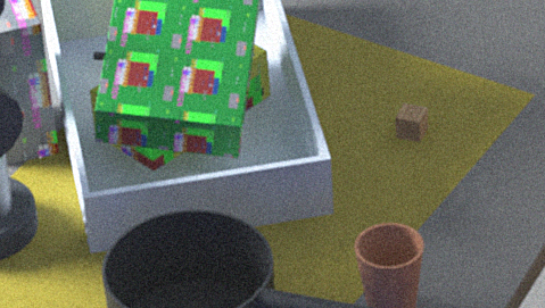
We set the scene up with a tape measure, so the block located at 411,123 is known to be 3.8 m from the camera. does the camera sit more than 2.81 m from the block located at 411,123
yep

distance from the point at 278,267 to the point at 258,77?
approx. 0.35 m

